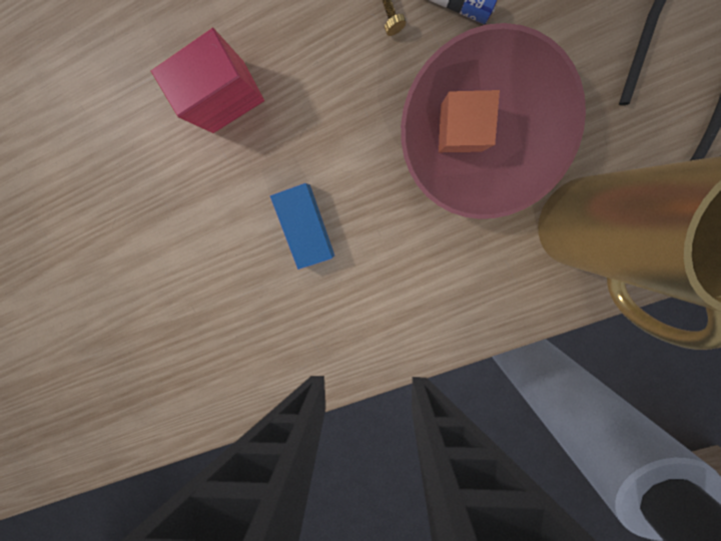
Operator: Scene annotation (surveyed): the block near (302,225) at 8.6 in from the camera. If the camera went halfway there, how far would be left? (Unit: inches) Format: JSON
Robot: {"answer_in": 4.3}
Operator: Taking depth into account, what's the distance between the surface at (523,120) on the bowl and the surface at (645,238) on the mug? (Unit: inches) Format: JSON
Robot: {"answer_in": 4.6}
